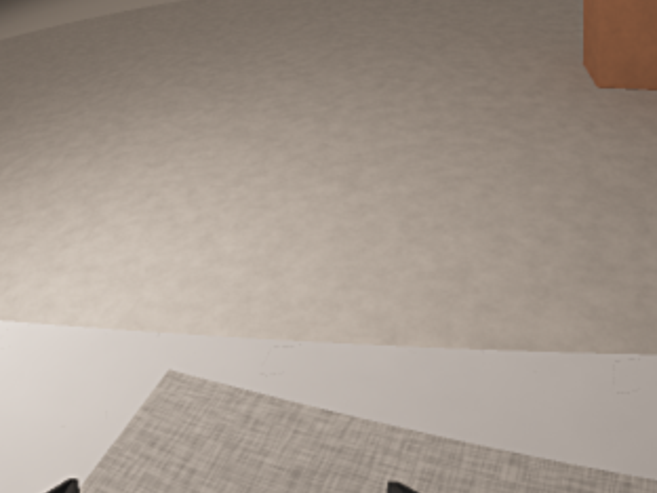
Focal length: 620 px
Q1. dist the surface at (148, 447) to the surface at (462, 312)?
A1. 104.5 cm

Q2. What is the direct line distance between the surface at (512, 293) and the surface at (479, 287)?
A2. 8 cm

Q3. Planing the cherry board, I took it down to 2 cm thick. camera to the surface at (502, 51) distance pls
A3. 264.9 cm

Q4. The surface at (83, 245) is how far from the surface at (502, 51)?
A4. 198.2 cm

